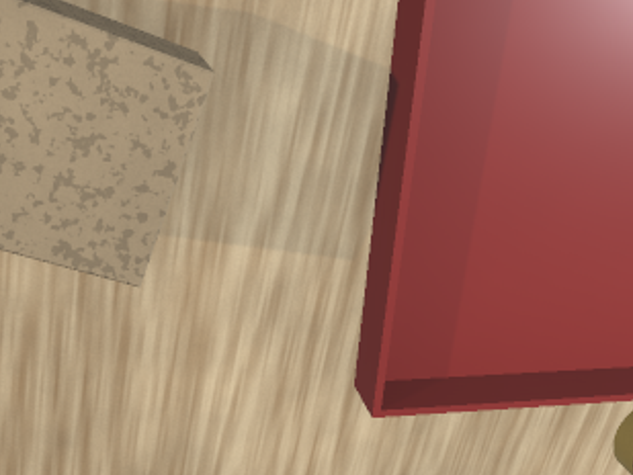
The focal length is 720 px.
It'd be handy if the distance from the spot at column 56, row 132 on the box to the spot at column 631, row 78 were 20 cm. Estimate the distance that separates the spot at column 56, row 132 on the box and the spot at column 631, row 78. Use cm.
20.9
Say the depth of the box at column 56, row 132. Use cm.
19
